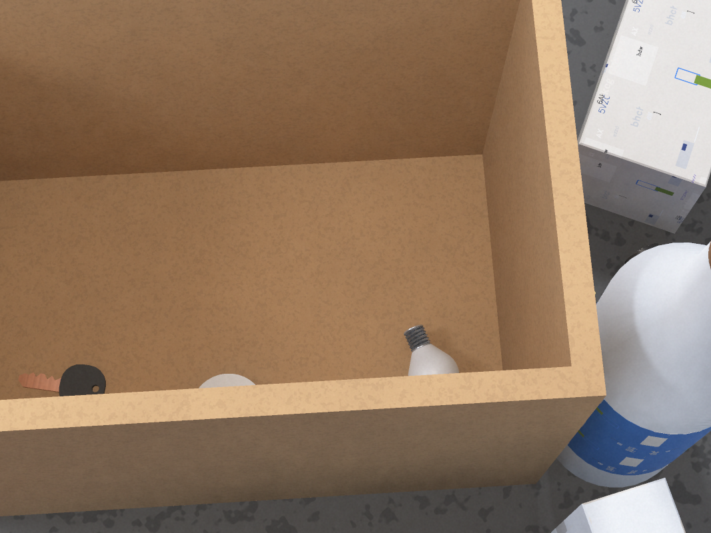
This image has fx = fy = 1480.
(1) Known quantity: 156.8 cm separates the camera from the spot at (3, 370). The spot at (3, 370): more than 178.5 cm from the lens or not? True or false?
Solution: False
